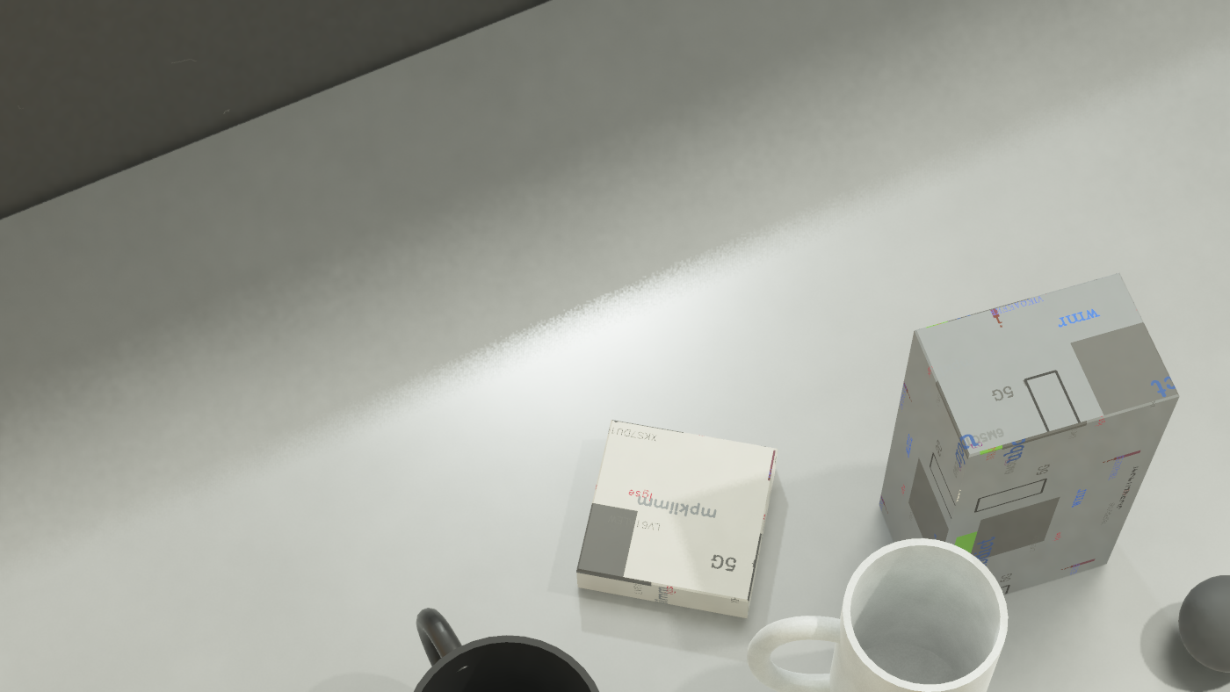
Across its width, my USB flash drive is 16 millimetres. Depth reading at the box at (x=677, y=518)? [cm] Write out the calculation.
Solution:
Actual size ~ 7.9 cm
Endpoints: (592, 502), (762, 533)
Size in pixels = sqrt((762 - 592)**2 + (533 - 502)**2) = 173 px
Focal length ~ 2260 px
Distance from the camera = focal length * actual size / size in pixels = 2260 * 7.9 / 173 = 103.2 cm
